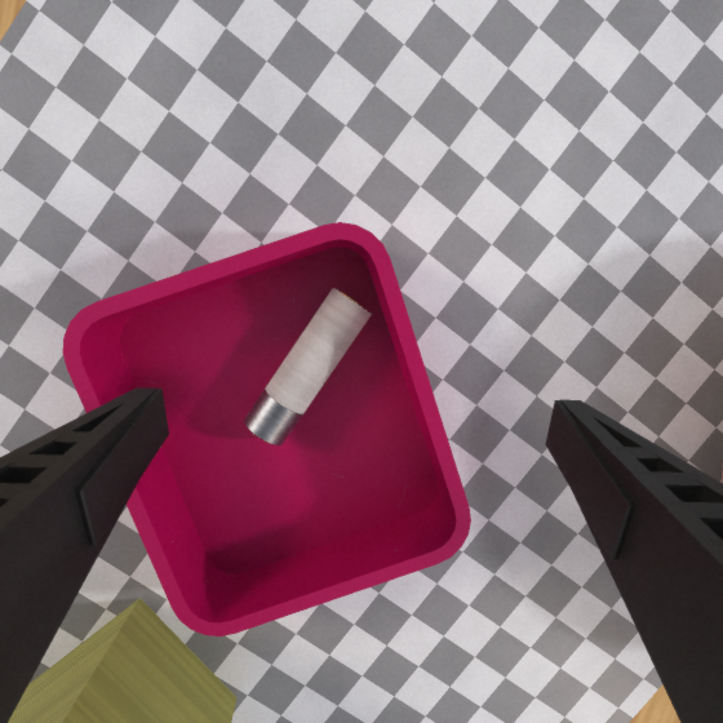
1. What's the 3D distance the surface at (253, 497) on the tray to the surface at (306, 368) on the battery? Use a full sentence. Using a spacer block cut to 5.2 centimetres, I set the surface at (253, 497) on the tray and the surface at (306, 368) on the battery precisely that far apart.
Measured in 3D, the distance from the surface at (253, 497) on the tray to the surface at (306, 368) on the battery is 5.2 centimetres.
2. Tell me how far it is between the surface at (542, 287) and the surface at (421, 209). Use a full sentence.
The straight-line distance between the surface at (542, 287) and the surface at (421, 209) is 4.8 centimetres.
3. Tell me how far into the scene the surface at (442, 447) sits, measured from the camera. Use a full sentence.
The distance from the camera to the surface at (442, 447) is 14.3 centimetres.
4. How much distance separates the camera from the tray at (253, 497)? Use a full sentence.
The camera sees the tray at (253, 497) at a depth of 16.9 centimetres.
